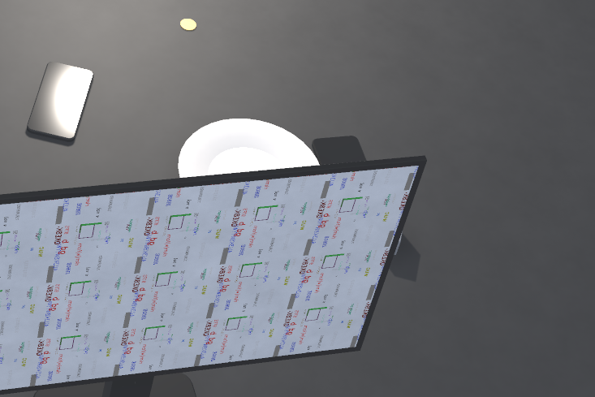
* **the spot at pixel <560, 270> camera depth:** 10 feet.
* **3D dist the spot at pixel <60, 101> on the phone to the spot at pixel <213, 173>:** 0.8 feet.
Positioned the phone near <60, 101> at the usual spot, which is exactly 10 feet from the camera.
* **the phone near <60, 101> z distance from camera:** 10 feet.
